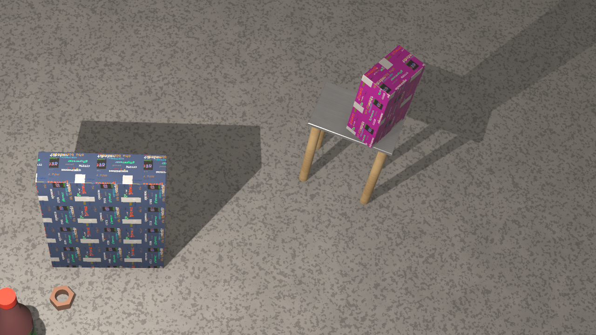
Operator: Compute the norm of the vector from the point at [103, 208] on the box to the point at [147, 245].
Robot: Roughly 0.5 feet.
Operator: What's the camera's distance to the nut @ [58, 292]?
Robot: Roughly 5.6 feet.
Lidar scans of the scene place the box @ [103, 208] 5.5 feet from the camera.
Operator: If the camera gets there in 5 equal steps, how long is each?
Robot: 1.1 feet.
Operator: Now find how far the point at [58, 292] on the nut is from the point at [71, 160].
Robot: Roughly 1.1 feet.
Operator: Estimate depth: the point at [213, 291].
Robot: Roughly 6.2 feet.
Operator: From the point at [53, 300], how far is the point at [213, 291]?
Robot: Roughly 1 foot.
